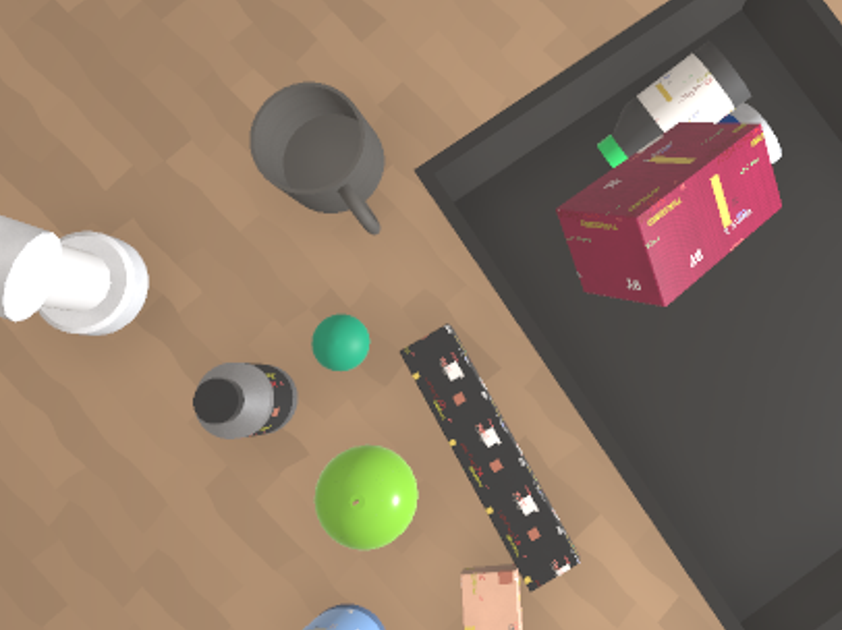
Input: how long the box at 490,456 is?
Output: 19.2 cm
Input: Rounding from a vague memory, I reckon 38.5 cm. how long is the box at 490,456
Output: 19.2 cm
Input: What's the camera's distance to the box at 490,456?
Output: 77.1 cm
